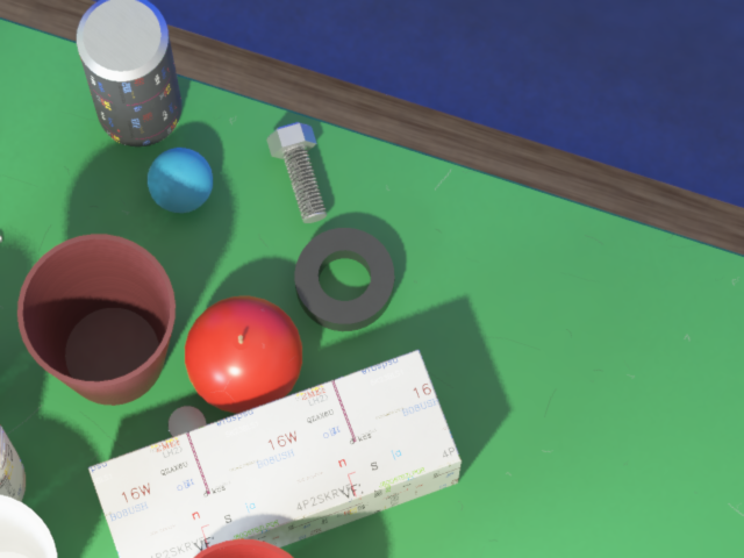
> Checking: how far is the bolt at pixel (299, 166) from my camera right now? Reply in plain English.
The camera depth at the bolt at pixel (299, 166) is 1.75 metres.
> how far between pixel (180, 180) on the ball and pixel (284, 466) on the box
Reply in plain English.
Straight-line distance, pixel (180, 180) on the ball to pixel (284, 466) on the box: 0.2 metres.
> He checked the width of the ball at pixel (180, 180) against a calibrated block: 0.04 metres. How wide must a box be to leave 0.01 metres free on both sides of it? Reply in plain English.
It works out to 0.06 metres.
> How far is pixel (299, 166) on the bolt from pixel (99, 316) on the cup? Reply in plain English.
The vector from pixel (299, 166) on the bolt to pixel (99, 316) on the cup has a length of 0.16 metres.
